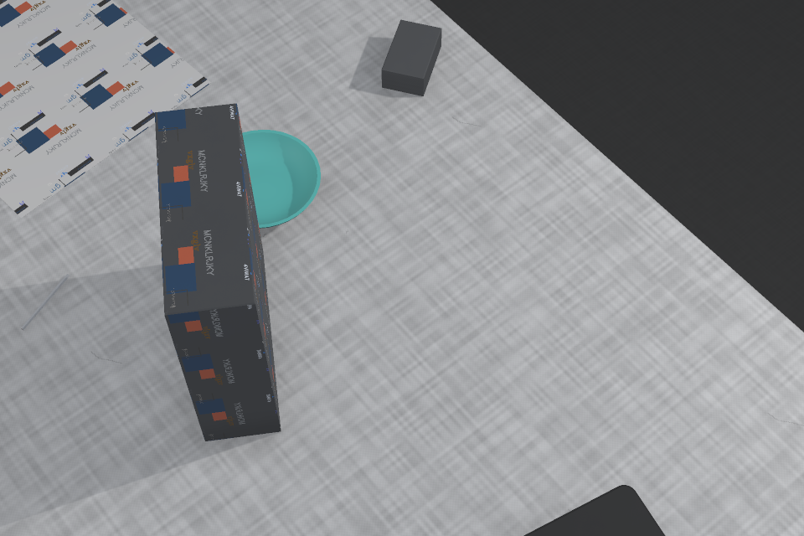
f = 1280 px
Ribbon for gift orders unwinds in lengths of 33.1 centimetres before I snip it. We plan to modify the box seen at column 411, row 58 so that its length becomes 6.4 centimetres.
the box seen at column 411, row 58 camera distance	114 centimetres
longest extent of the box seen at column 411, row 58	6.6 centimetres
